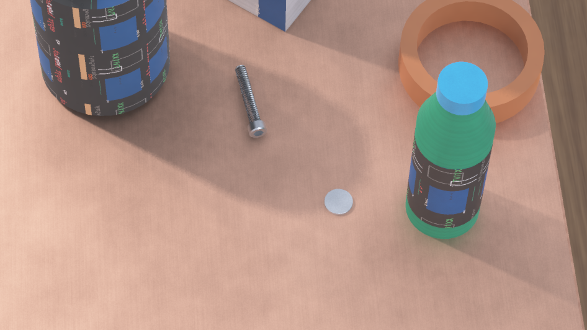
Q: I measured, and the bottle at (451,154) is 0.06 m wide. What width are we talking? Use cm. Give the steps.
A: True span = 6.0 cm (as stated)
No estimate is needed, so the answer is 6.0 cm.
